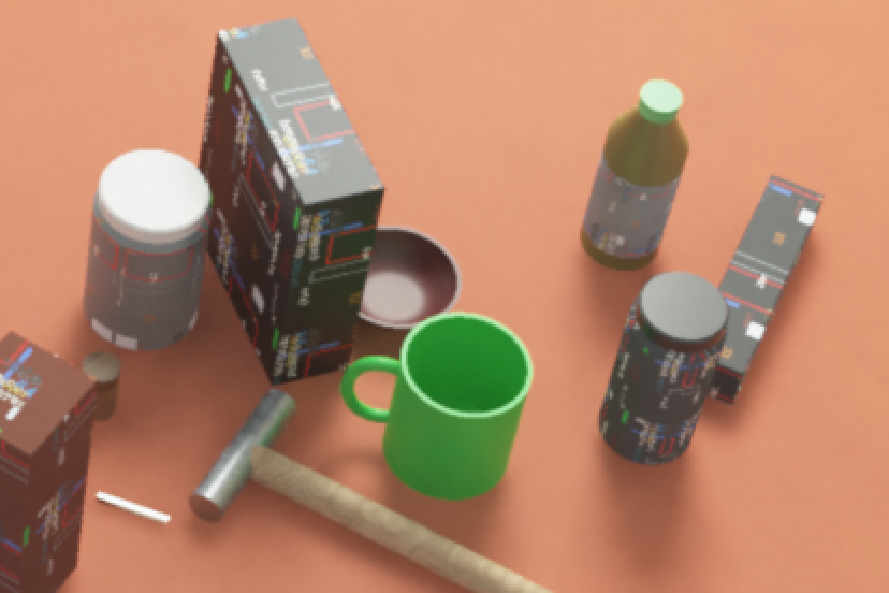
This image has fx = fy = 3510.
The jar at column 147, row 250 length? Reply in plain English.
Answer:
Along its longest axis, the jar at column 147, row 250 measures 14 centimeters.
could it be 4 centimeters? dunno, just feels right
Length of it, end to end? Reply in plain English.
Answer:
The longest visible dimension of the jar at column 147, row 250 is 14 centimeters.
